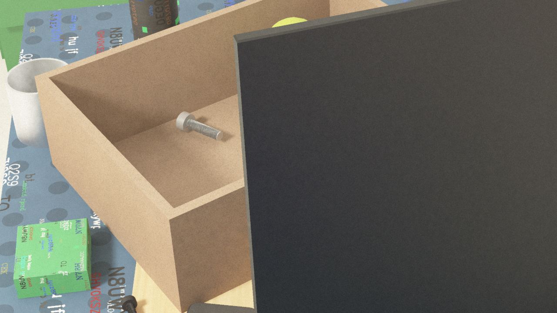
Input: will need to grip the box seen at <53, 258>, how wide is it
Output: 7.5 cm
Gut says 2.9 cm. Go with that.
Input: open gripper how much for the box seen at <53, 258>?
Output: 7.5 cm
